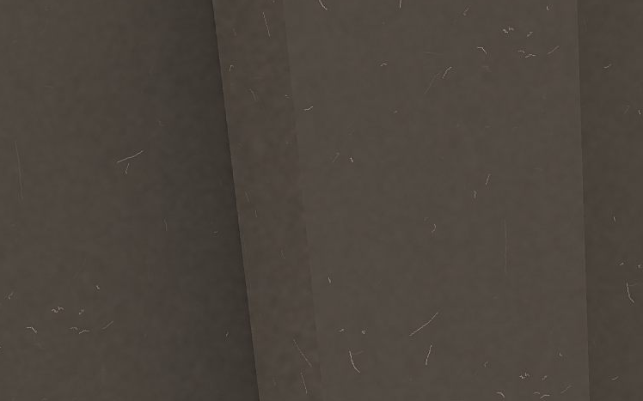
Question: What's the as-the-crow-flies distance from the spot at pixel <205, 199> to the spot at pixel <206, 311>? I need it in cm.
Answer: ~2.4 centimetres.

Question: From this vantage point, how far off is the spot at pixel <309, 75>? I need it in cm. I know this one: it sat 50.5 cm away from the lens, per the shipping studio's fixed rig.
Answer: 50.5 centimetres.

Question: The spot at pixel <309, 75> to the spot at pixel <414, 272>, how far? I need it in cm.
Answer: ~5.2 centimetres.

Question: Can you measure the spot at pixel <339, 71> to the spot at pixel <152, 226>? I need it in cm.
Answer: ~5.2 centimetres.

